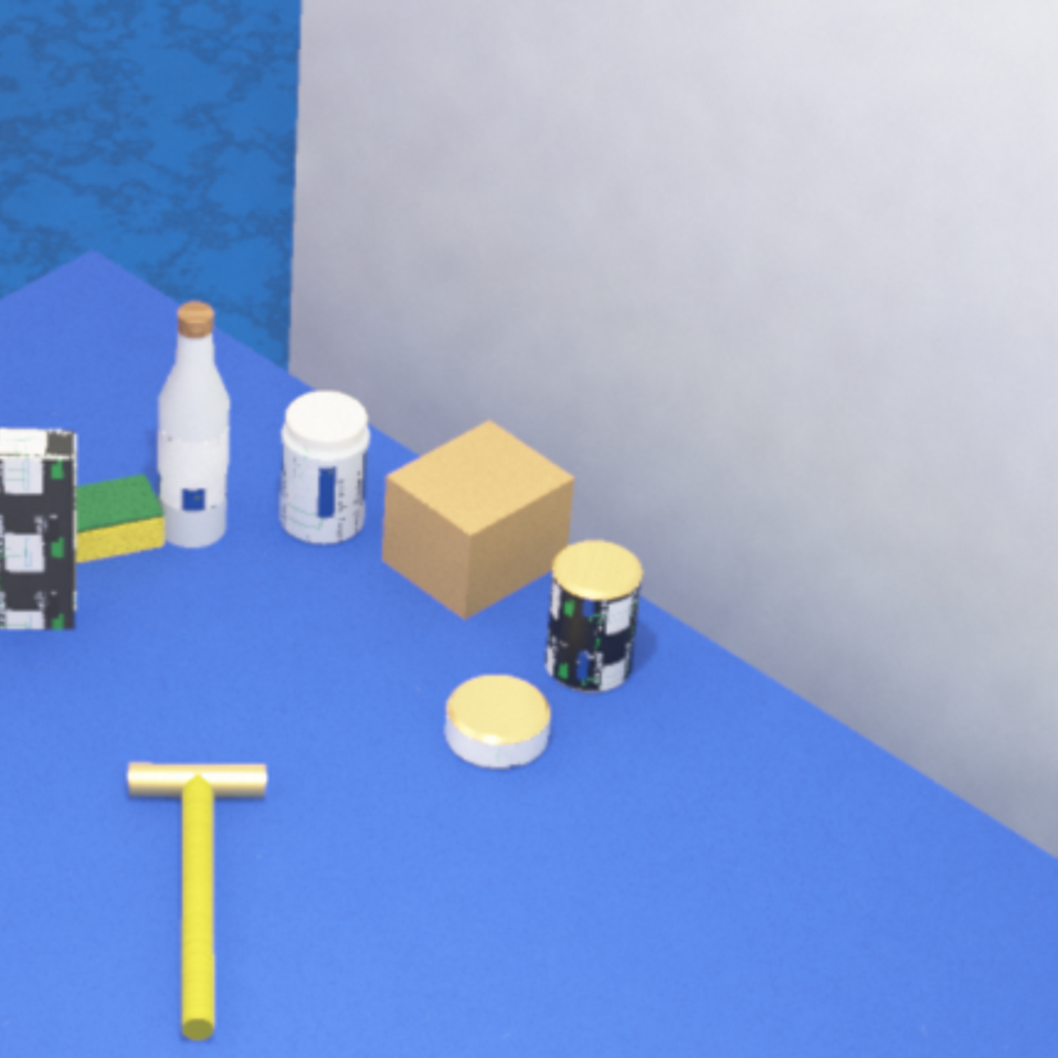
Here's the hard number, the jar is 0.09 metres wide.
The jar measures 0.09 metres across.
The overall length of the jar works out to 0.16 metres.
